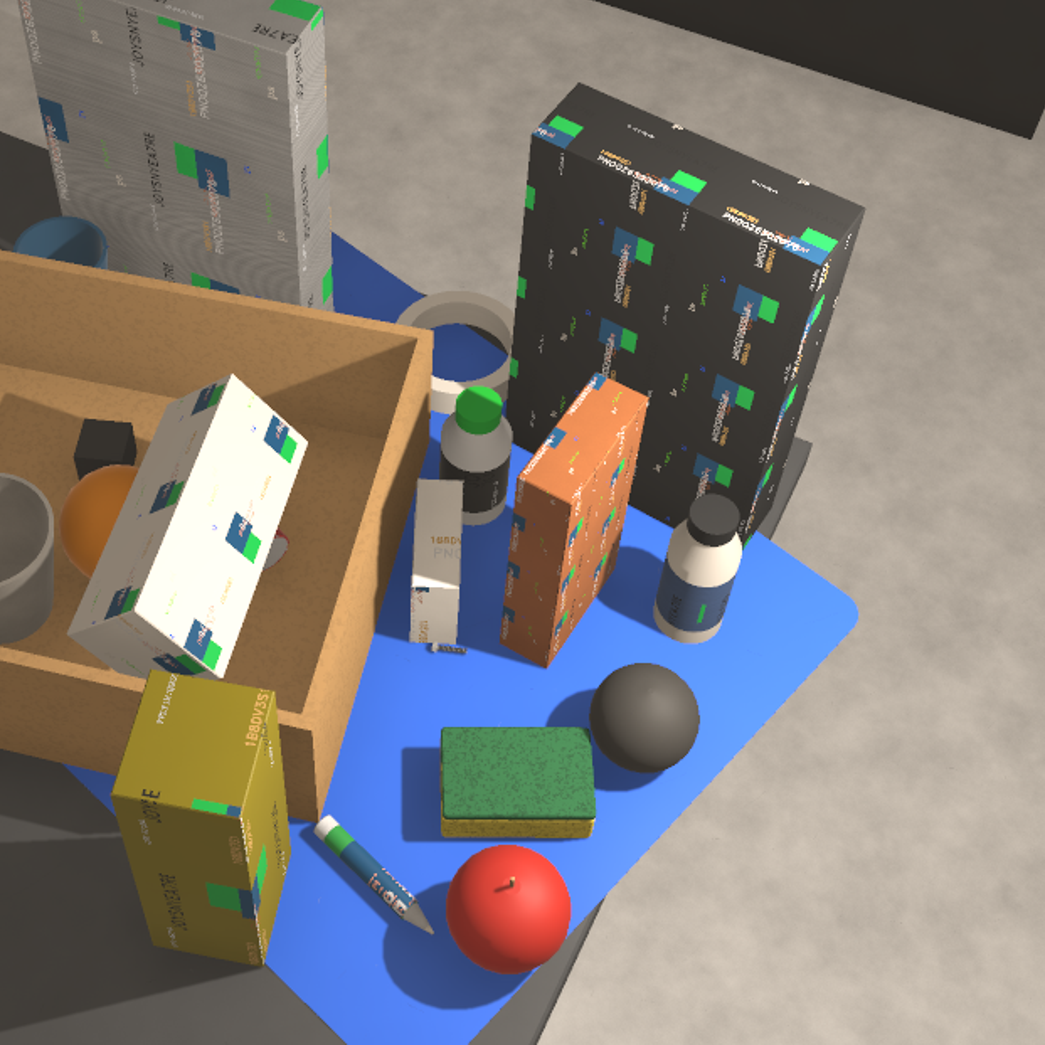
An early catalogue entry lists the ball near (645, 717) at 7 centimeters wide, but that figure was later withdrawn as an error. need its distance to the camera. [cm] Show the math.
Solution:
True size ≈ 6.5 cm
Endpoints: (589, 717), (699, 717)
Size in the image = 699 - 589 = 110 px
Focal length ≈ 1720 px
Depth = focal length × true size / size in the image = 1720 × 6.5 / 110 = 101.6 cm
